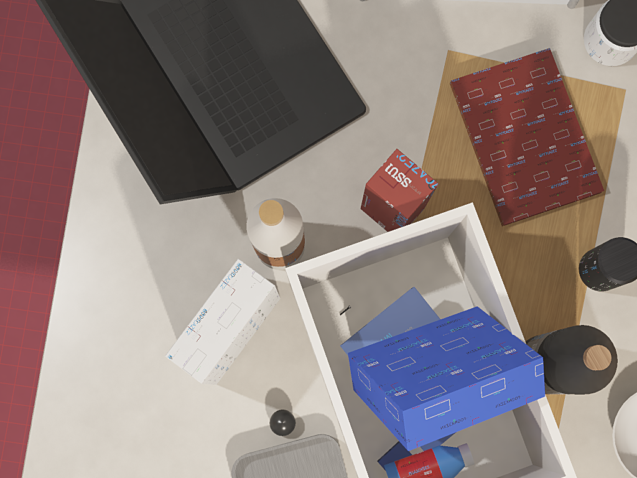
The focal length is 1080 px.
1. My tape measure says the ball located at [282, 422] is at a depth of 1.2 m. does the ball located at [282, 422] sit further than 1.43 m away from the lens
no
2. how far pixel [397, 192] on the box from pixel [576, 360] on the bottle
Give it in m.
approx. 0.24 m
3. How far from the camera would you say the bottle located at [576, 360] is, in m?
approx. 1.02 m
